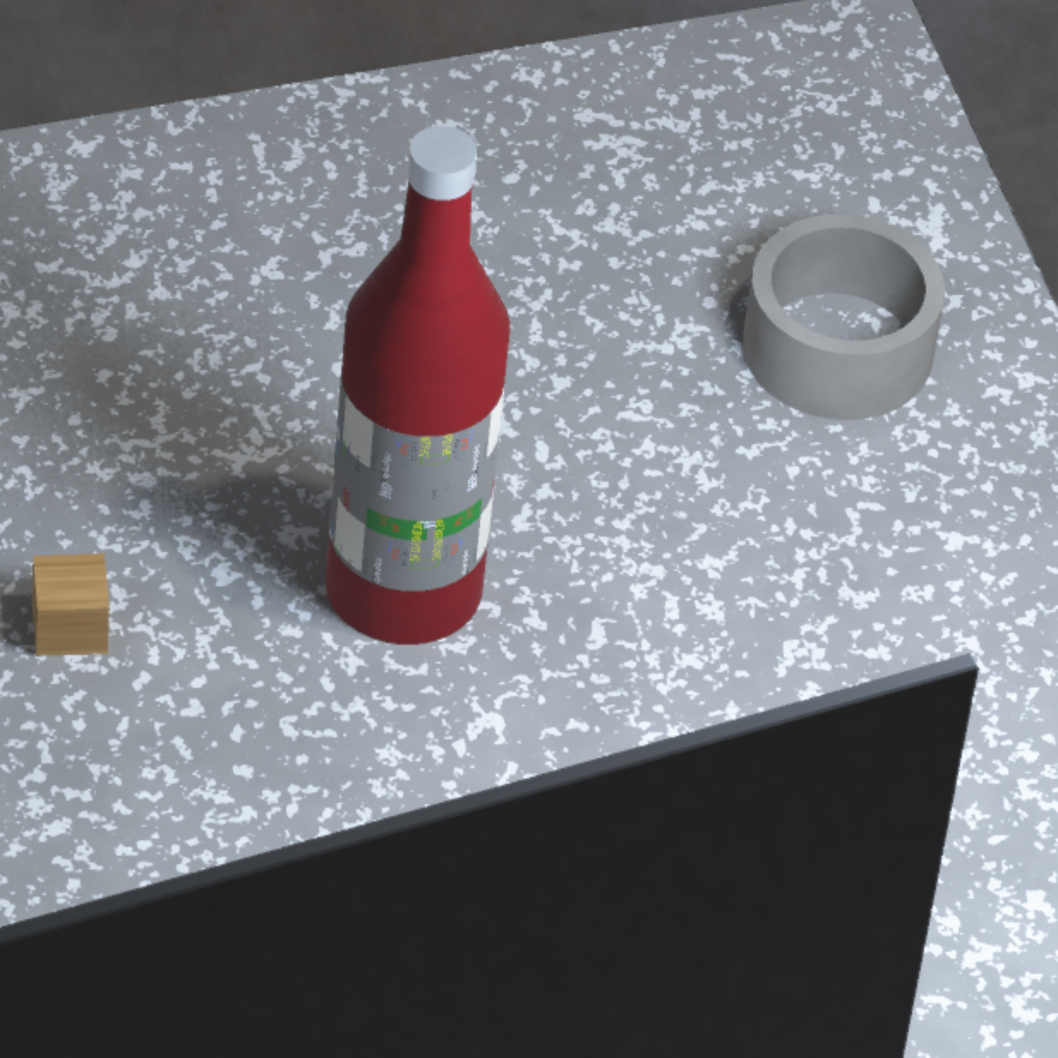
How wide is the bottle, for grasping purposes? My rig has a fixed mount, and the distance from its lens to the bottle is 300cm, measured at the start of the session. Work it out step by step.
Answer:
Distance from the camera = 300.0 cm, as given
Edges: (342, 378), (502, 391)
Apparent size = √((502 − 342)² + (391 − 378)²) = 161 px
Focal length ≈ 6610 px
True size = distance from the camera × apparent size ÷ focal length = 300.0 × 161 ÷ 6610 = 7.3 cm
